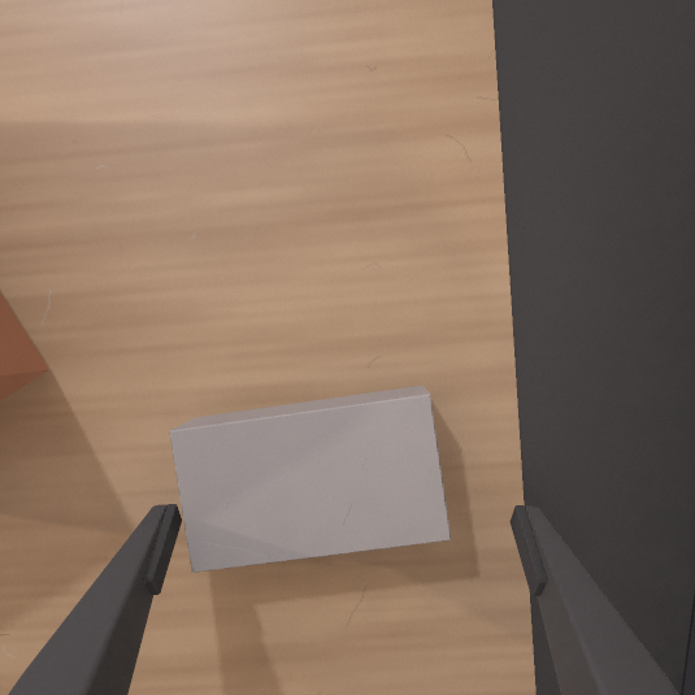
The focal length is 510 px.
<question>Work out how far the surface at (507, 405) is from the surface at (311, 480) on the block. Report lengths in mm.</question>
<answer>56 mm</answer>
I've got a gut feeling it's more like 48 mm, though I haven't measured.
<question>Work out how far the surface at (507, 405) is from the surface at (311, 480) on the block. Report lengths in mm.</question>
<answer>56 mm</answer>
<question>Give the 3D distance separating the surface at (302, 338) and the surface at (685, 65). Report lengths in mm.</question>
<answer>123 mm</answer>
